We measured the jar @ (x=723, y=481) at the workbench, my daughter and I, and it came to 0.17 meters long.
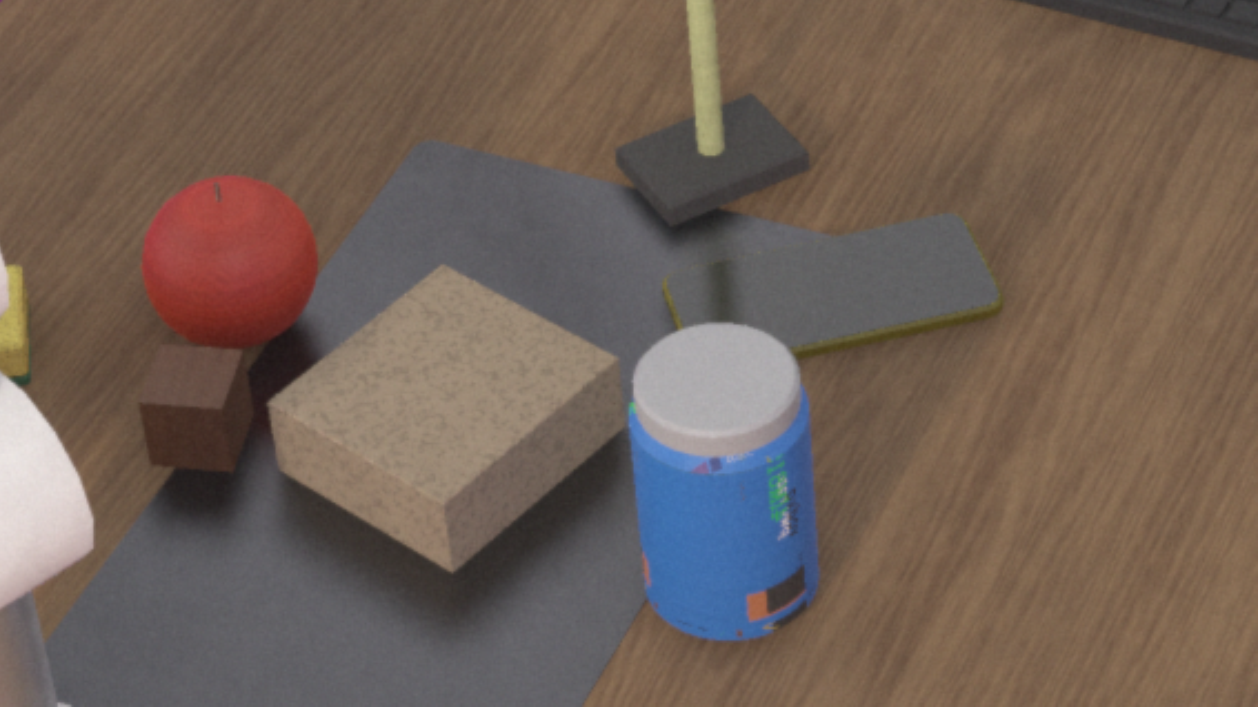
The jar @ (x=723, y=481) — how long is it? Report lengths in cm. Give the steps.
Real span ≈ 17.0 cm (from the question)
So the length is 17.0 cm.
